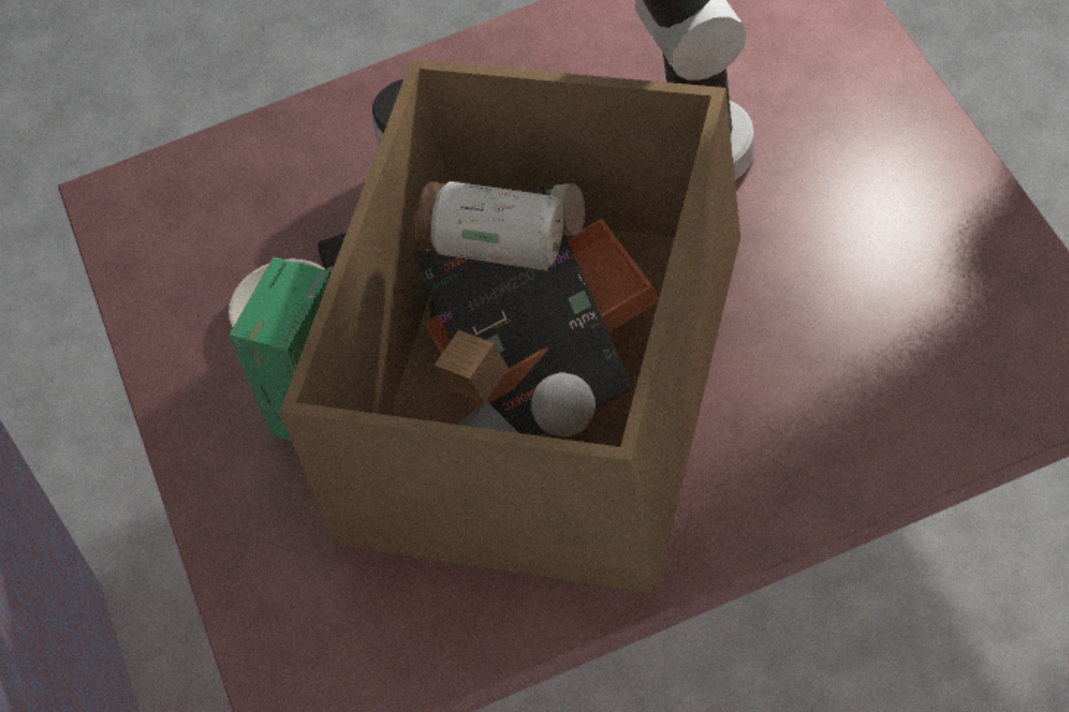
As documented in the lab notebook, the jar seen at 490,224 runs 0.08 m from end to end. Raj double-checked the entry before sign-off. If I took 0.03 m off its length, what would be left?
0.05 m
